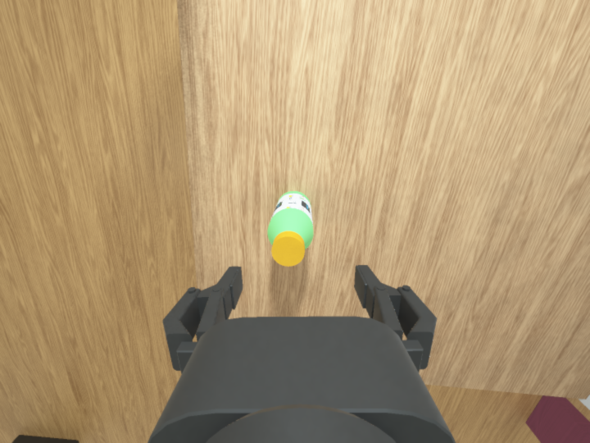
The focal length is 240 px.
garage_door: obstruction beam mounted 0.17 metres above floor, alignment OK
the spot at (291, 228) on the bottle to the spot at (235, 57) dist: 0.22 metres.
